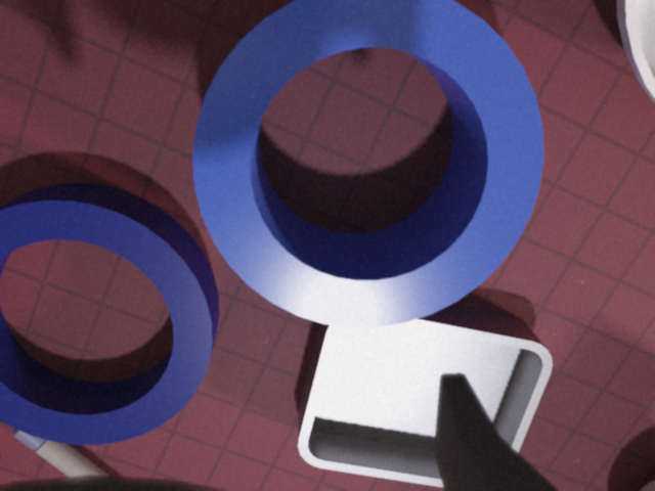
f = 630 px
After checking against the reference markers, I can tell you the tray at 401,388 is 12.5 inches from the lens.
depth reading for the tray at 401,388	12.5 inches
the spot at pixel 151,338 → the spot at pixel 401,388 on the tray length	5 inches
